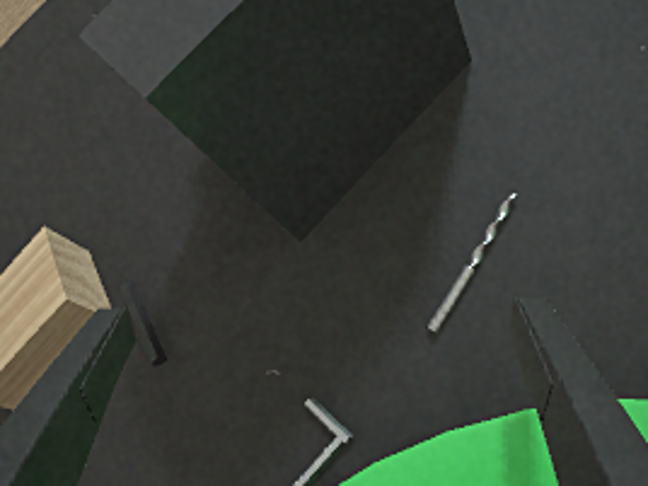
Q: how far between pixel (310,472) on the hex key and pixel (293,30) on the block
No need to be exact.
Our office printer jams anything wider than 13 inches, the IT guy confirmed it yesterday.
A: 5 inches or so.
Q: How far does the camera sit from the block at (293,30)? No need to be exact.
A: The block at (293,30) sits about 6 inches away.
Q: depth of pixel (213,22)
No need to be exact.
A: It's about 5 inches away.
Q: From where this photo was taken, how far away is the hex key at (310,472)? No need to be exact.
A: The depth is 6 inches.
